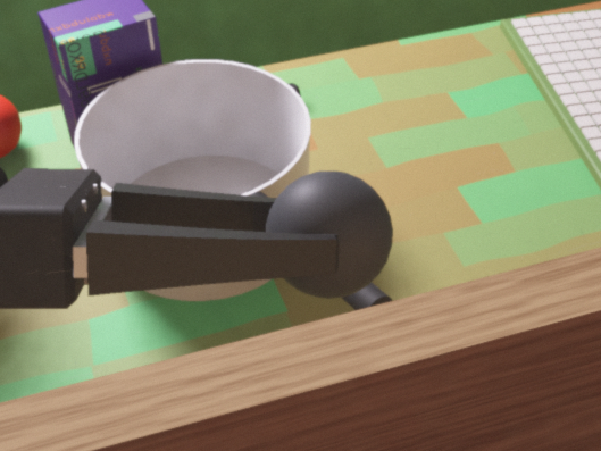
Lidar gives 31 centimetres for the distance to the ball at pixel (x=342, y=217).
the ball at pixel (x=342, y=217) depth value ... 31 centimetres
